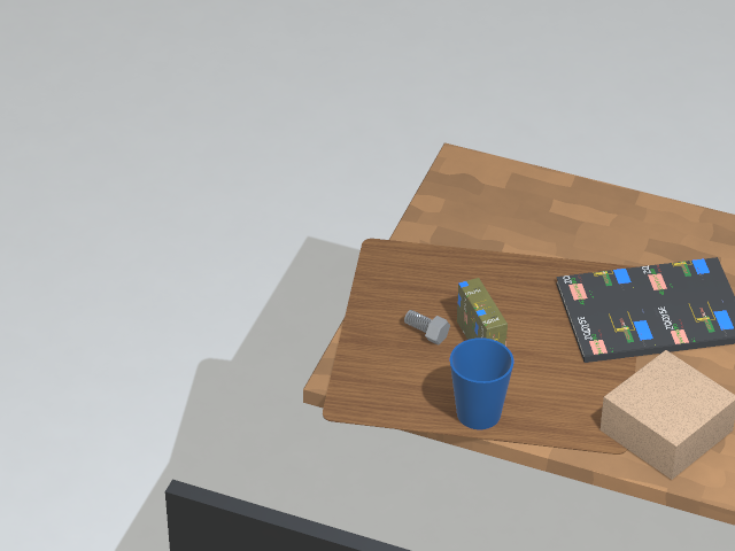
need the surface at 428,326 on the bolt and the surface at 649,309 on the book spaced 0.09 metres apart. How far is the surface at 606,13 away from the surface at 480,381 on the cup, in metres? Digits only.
2.07

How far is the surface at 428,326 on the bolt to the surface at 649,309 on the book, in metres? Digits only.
0.29

